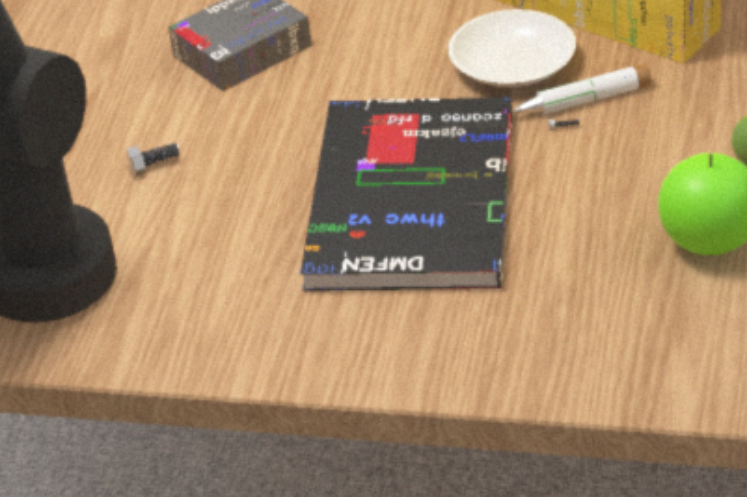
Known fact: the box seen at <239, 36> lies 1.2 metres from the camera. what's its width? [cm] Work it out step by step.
Depth ≈ 120.0 cm (as stated)
Edges: (186, 63), (296, 8)
Span in pixels = √((296 − 186)² + (63 − 8)²) = 123 px
Focal length ≈ 2230 px
Real span = depth × span in pixels ÷ focal length = 120.0 × 123 ÷ 2230 = 6.6 cm
